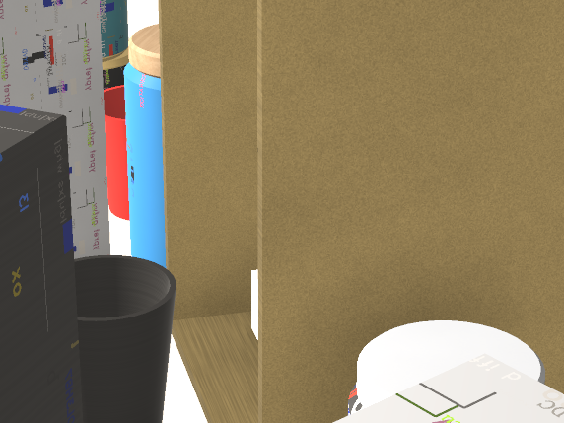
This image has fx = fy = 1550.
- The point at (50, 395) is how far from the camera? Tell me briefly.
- Roughly 626 millimetres from the viewpoint.
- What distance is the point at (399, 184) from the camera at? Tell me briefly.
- Roughly 644 millimetres from the viewpoint.
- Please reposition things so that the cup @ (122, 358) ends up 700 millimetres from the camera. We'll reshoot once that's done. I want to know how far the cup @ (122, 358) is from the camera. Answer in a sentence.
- That's 732 millimetres.
